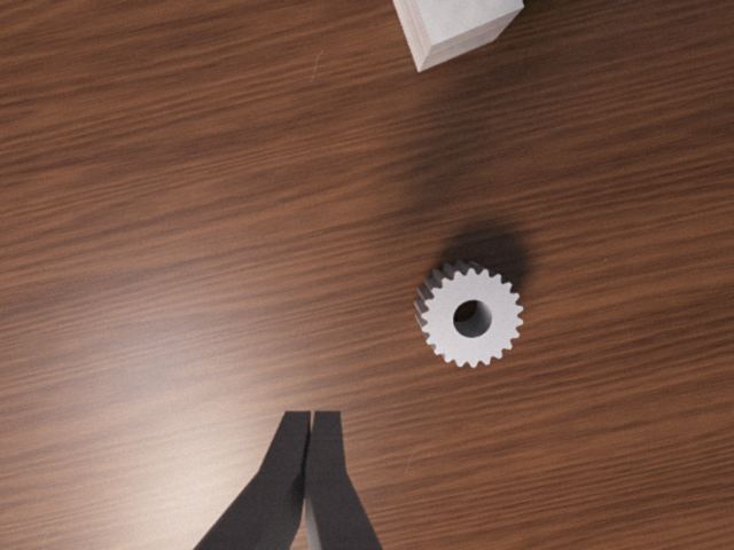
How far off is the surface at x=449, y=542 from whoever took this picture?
8.1 in
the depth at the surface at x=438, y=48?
5.7 in
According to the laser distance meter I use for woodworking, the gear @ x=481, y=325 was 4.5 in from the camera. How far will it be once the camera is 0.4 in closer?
4.1 in
